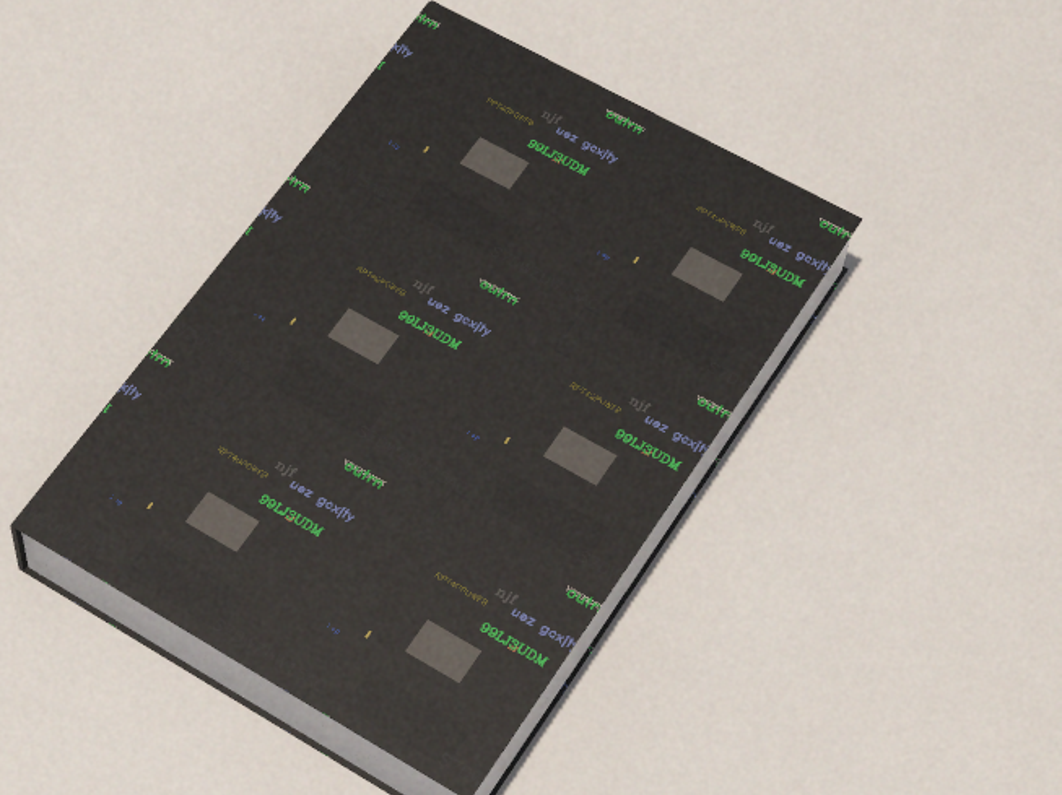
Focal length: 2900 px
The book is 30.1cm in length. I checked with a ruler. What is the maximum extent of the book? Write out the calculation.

Physical span ≈ 30.1 cm (your figure)
So the length is 30.1 cm.
